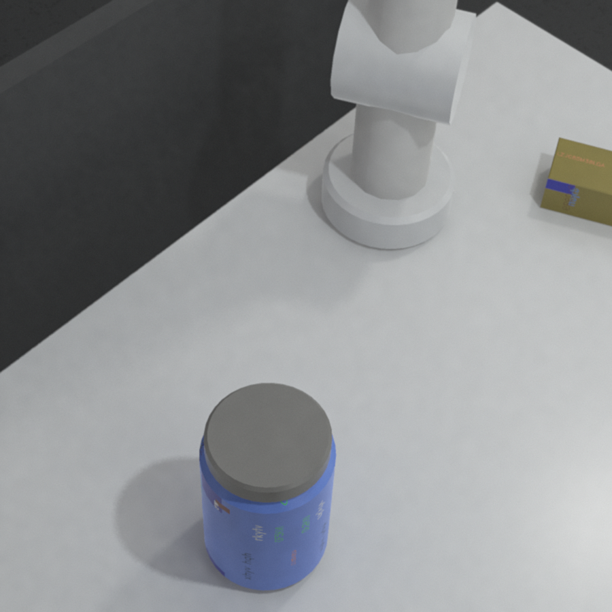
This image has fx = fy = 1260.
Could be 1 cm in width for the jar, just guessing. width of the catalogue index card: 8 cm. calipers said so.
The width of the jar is 7 cm.
